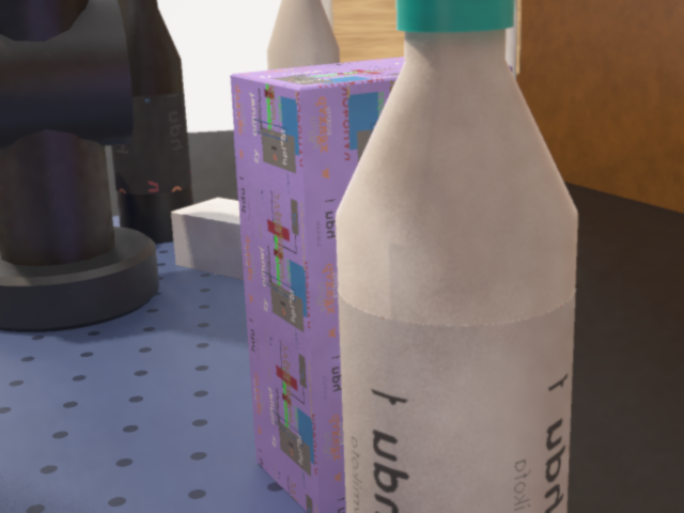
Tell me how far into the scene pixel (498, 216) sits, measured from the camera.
23.4 cm
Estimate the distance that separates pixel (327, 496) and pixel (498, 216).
17.7 cm
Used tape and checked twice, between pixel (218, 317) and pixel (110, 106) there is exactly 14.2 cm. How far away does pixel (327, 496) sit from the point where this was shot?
37.1 cm
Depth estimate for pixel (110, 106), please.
57.1 cm
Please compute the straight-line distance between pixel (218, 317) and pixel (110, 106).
14.2 cm
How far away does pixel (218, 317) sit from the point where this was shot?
59.5 cm
